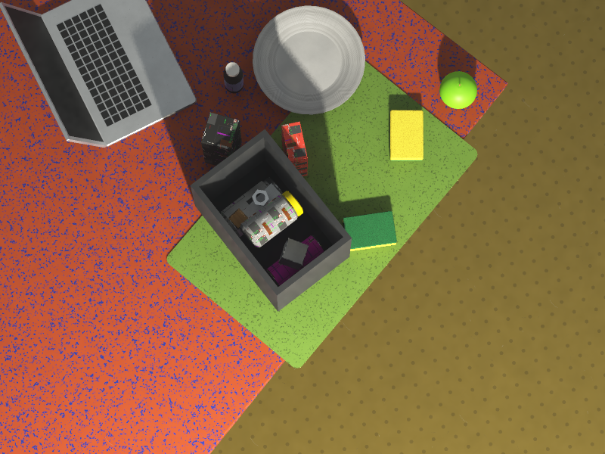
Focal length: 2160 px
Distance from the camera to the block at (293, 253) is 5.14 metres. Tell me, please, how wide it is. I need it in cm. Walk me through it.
Depth ≈ 514.0 cm, as given
Edge pixels: (283, 250), (304, 258)
Span in pixels = sqrt((304 - 283)^2 + (258 - 250)^2) = 22 px
Actual span = depth * span in pixels / focal length = 514.0 * 22 / 2160 = 5.2 cm
